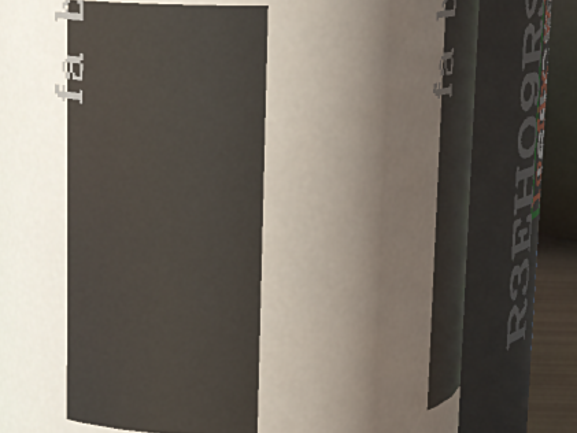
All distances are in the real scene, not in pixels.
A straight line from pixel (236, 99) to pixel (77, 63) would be 1.6 cm long.
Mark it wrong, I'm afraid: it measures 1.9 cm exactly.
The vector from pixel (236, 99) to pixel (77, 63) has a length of 1.9 cm.
